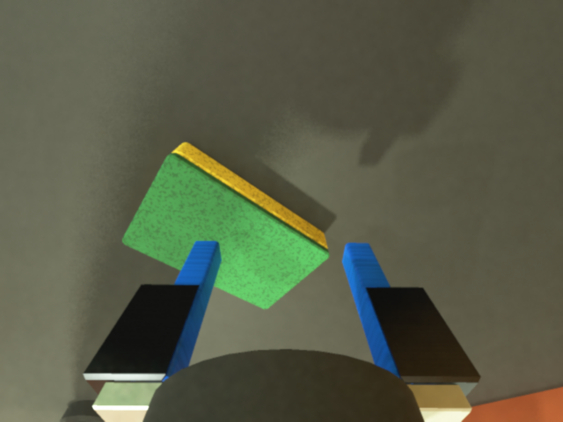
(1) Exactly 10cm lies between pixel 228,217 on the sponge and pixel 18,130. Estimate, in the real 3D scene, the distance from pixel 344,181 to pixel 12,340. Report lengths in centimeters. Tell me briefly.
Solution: 29cm
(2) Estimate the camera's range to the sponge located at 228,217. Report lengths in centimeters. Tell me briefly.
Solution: It's 10.8cm away.
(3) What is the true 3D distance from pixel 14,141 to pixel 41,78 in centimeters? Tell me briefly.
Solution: I get 3.6cm.
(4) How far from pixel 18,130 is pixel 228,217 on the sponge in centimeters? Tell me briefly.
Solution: It comes to 10cm.
